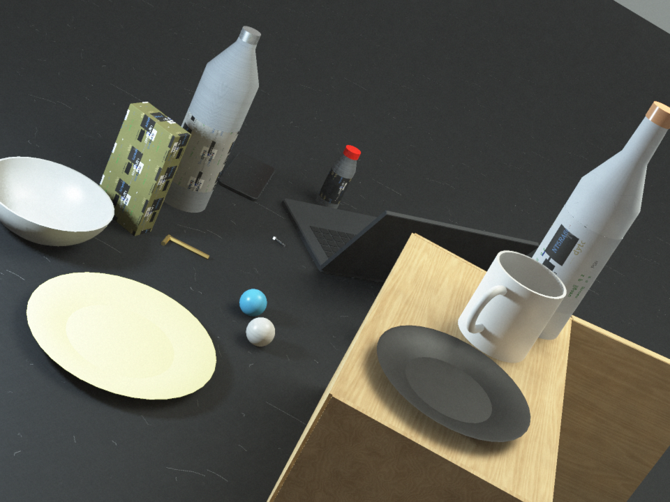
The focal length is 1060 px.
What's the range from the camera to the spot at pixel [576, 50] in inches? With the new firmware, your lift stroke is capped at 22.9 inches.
165.3 inches
